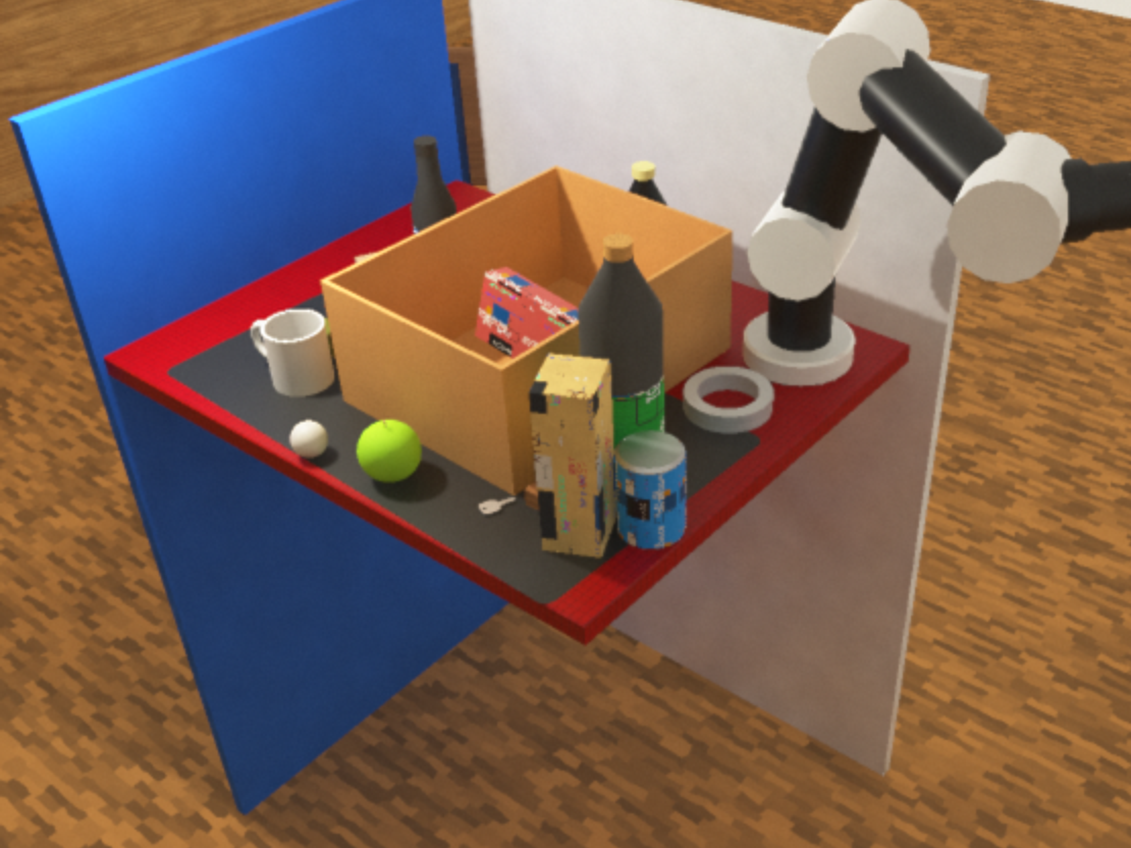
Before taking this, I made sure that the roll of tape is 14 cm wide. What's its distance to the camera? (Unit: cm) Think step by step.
Actual size = 14.0 cm (as stated)
Endpoints: (685, 400), (771, 400)
Size in the image = 771 - 685 = 86 px
Focal length ≈ 1330 px
Distance from the camera = focal length × actual size / size in the image = 1330 × 14.0 / 86 = 216.5 cm
